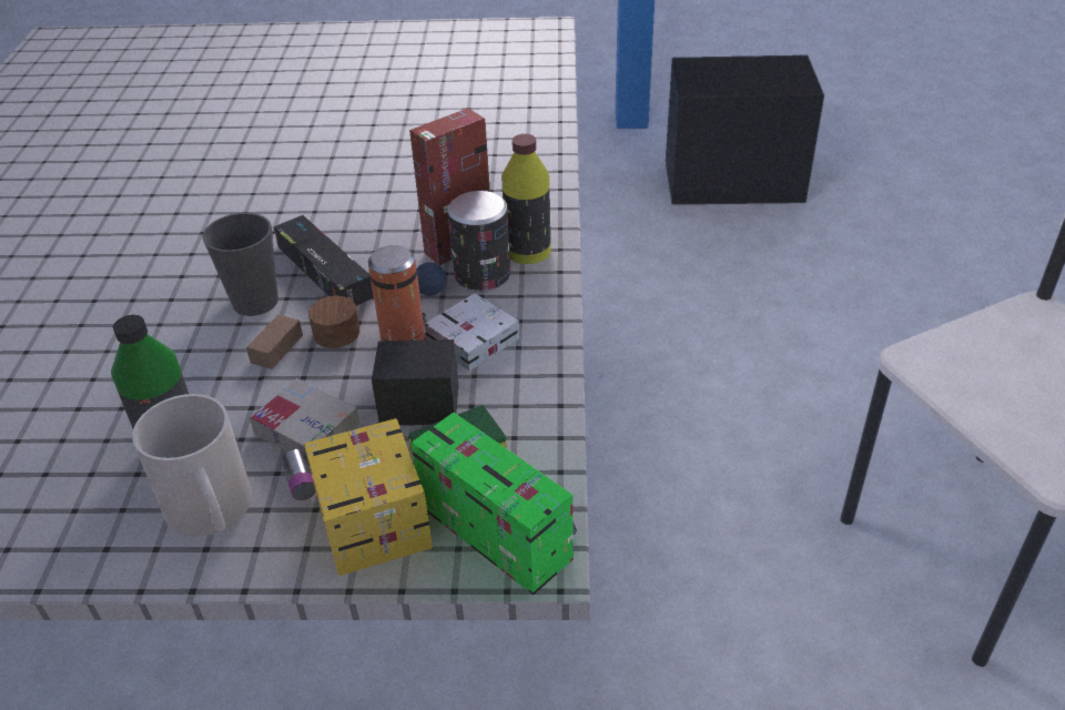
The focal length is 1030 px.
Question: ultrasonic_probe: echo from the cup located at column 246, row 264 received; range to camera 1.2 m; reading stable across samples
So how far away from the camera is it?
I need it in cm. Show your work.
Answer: Distance ~ 120.0 cm (your figure)
So the depth is 120.0 cm.
